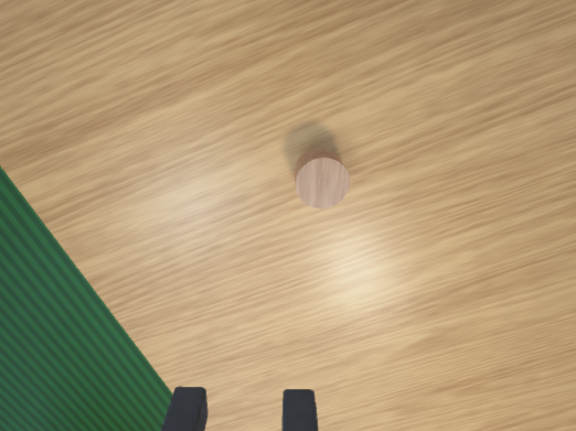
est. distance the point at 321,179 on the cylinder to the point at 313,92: 6.1 cm
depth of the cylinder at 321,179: 25 cm
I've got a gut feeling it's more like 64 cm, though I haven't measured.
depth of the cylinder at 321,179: 25 cm
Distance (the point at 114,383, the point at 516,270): 141.4 cm
